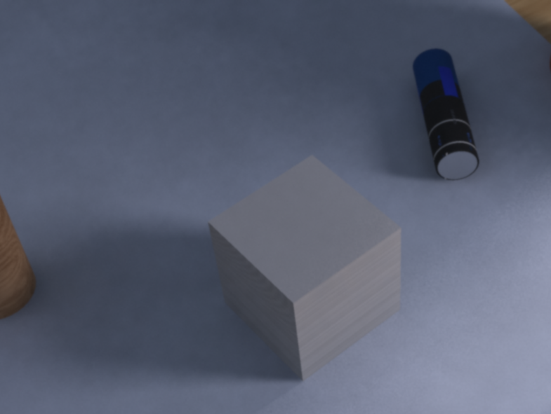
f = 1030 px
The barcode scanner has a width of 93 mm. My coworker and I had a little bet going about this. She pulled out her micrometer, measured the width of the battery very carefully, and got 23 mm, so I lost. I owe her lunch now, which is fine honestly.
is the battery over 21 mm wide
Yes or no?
yes

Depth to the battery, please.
around 567 mm

